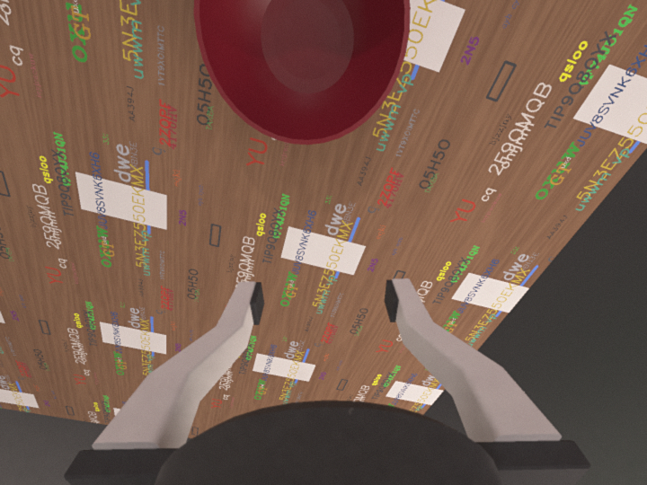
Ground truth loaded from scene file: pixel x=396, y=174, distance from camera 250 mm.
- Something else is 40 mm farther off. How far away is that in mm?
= 290
